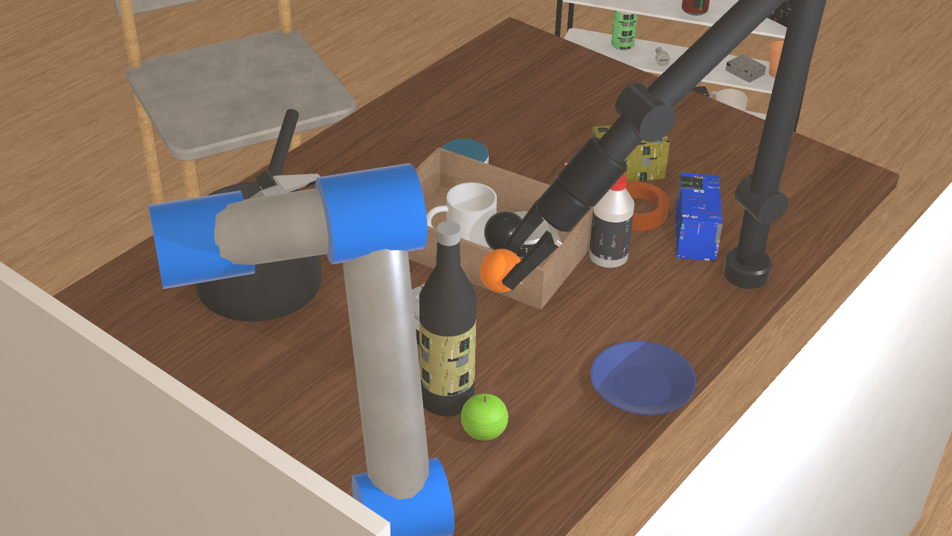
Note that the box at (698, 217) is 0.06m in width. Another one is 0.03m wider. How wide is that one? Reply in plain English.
It works out to 0.09m.
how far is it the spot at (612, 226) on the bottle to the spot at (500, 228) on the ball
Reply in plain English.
Straight line: 0.15m.
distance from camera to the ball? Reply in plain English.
1.67m.
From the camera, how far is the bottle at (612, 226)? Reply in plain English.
Depth: 1.69m.
